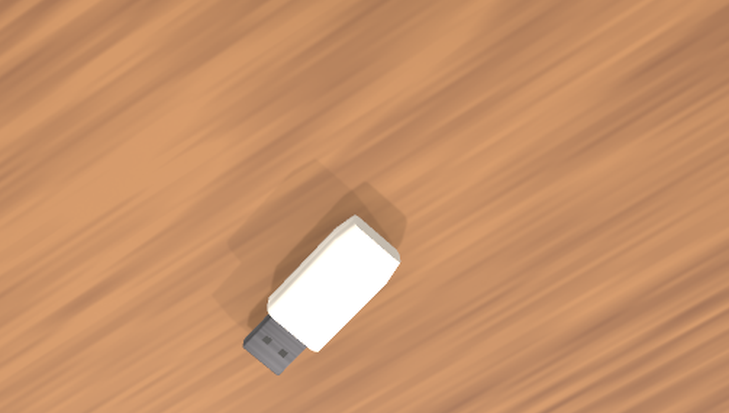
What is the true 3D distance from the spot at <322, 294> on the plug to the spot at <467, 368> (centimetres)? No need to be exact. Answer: 5
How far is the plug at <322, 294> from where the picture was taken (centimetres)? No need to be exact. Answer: 24
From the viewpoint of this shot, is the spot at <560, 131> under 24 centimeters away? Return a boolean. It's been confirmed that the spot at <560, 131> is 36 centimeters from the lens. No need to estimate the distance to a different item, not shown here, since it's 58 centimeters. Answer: false
